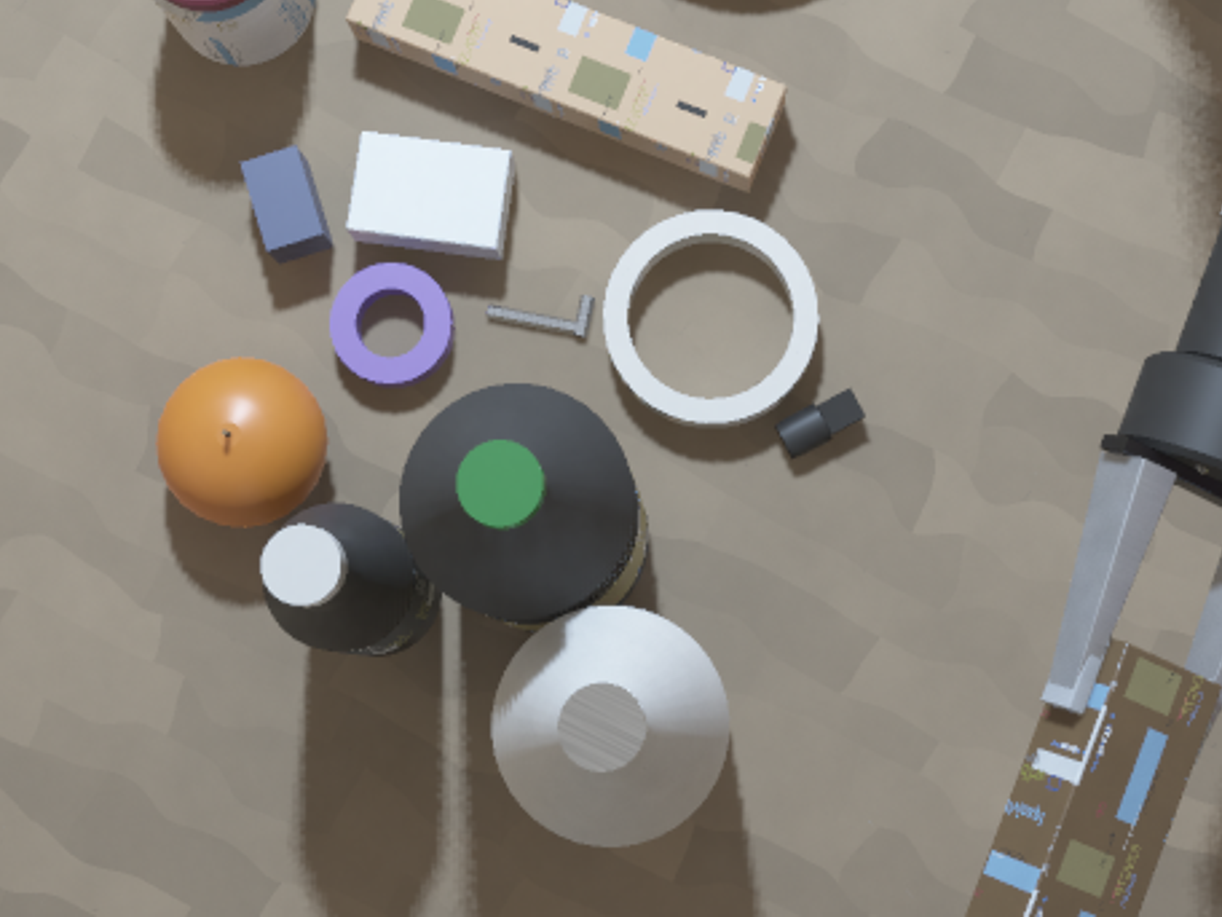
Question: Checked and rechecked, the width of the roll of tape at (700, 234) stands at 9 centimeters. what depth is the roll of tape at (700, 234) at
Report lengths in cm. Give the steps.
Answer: Actual span = 9.0 cm (your figure)
Opposite edges: (604, 319), (816, 319)
Span in the image = 816 − 604 = 212 px
Focal length ≈ 2750 px
Depth = focal length × actual span ÷ span in the image = 2750 × 9.0 ÷ 212 = 116.7 cm
